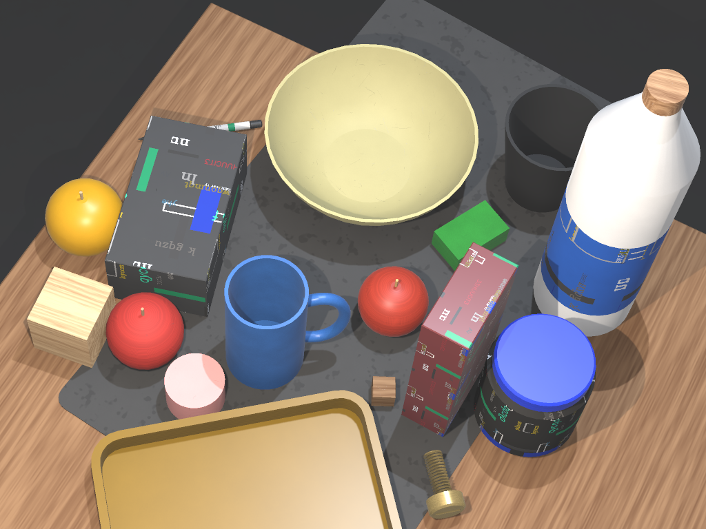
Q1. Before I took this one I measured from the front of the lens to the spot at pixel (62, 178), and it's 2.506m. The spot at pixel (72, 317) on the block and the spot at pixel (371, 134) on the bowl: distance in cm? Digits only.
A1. 40.5

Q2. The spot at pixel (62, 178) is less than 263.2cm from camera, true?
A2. yes

